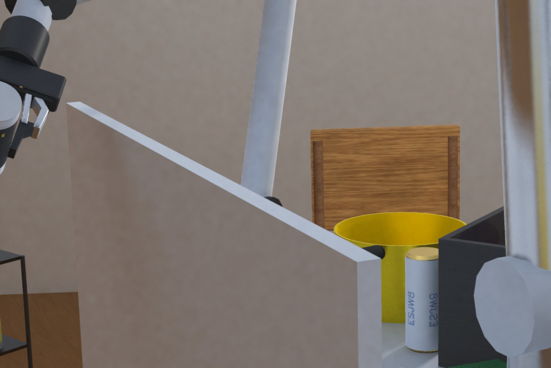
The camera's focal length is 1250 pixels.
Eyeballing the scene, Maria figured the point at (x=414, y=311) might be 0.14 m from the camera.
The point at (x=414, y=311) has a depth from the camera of 1.65 m.
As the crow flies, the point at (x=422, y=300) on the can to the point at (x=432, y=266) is 0.05 m.
